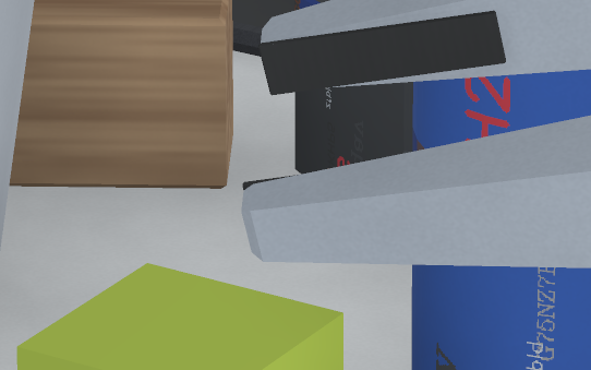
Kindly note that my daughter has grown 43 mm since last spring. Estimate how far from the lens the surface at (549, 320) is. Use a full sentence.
The surface at (549, 320) is at a depth of 863 mm.
